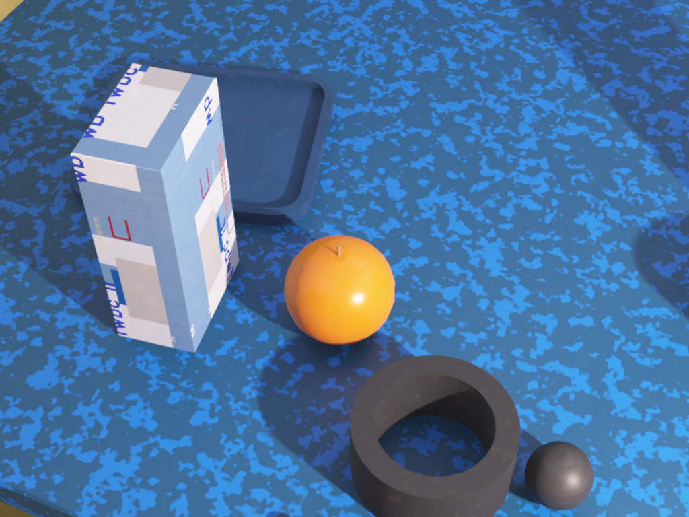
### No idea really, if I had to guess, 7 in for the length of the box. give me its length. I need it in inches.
Approx. 8 in.

